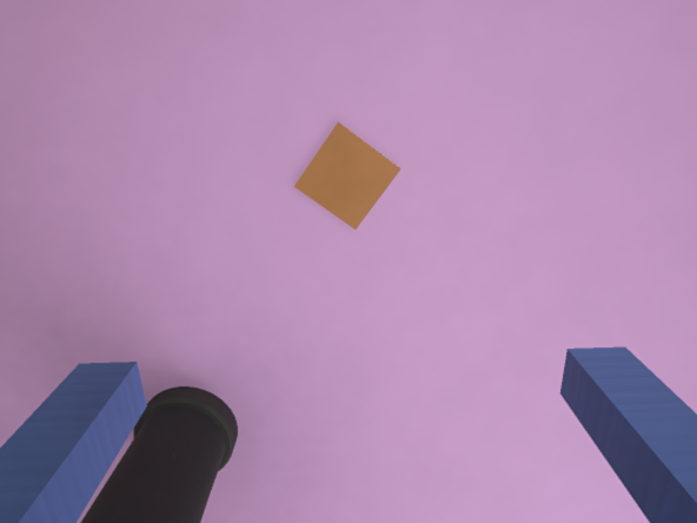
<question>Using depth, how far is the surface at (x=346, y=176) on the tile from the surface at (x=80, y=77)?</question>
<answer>206 mm.</answer>
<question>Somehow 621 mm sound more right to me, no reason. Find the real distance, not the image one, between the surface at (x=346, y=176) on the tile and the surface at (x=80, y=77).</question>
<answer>206 mm.</answer>
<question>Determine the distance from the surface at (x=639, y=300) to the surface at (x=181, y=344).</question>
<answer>394 mm.</answer>
